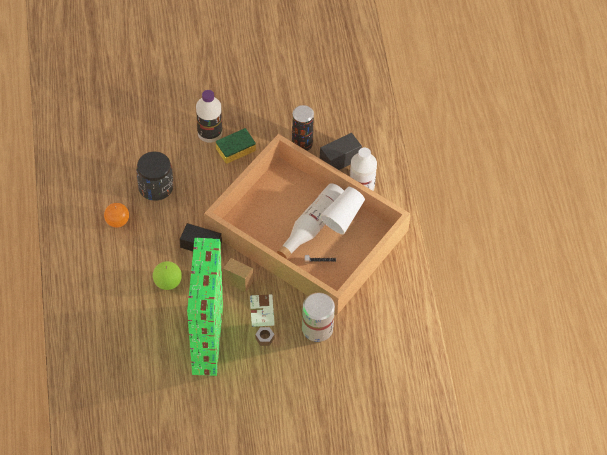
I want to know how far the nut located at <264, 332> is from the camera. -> 4 meters
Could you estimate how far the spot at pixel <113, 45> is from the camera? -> 4.48 meters
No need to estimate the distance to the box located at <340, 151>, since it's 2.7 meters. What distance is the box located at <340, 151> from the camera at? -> 2.7 meters
